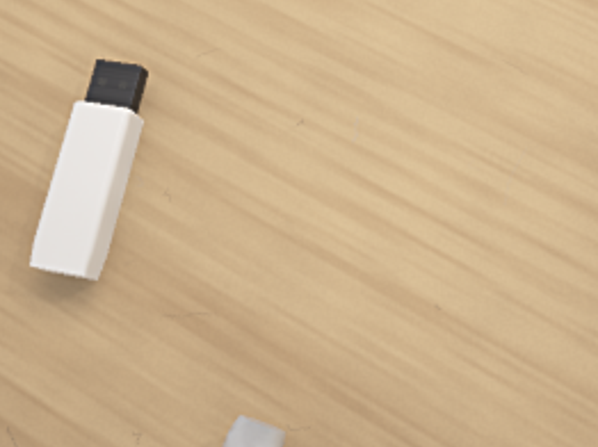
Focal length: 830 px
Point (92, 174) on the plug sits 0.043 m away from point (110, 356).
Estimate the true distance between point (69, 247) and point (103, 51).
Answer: about 0.054 m
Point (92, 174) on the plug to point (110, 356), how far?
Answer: 0.043 m
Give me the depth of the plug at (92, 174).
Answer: about 0.205 m
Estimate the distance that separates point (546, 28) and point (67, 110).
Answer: about 0.122 m
